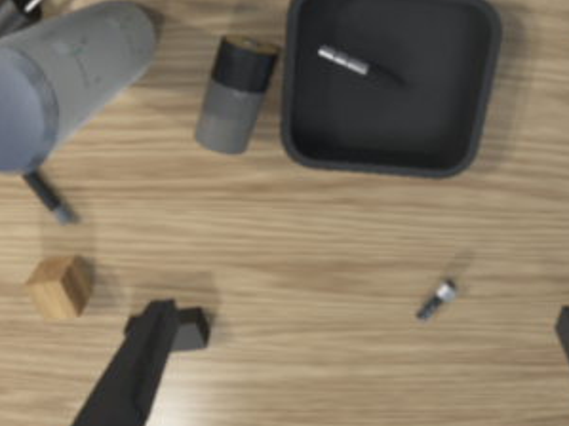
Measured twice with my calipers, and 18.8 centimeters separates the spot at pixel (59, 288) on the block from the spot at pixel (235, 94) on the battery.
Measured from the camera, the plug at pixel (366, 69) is 27.9 centimeters away.
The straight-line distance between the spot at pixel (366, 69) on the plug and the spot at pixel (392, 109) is 3.2 centimeters.
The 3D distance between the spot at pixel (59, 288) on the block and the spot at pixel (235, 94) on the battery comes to 18.8 centimeters.
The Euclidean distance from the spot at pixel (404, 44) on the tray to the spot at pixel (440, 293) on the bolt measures 17.5 centimeters.
